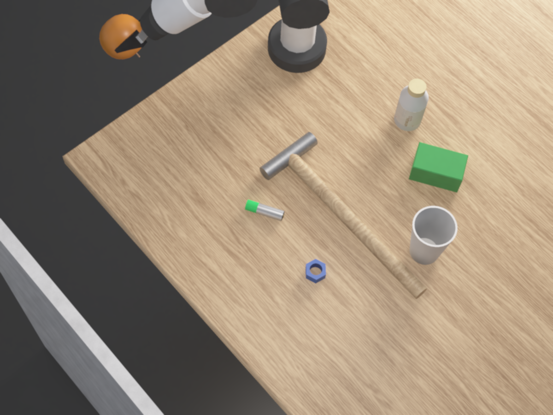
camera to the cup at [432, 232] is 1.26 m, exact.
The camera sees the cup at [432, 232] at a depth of 1.26 m.
